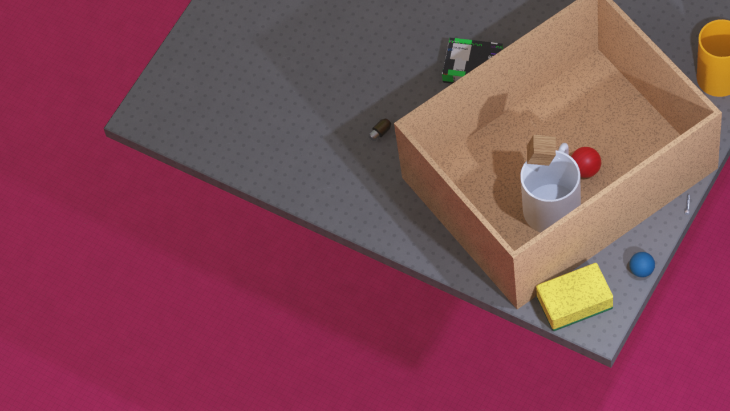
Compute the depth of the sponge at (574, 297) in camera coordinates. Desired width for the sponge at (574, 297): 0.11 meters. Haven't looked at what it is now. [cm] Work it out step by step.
Actual span ≈ 7.5 cm
Edges: (566, 274), (583, 320)
Apparent span = sqrt((583 - 566)^2 + (320 - 274)^2) = 49 px
Focal length ≈ 2510 px
Depth = focal length * actual span / apparent span = 2510 * 7.5 / 49 = 384.2 cm
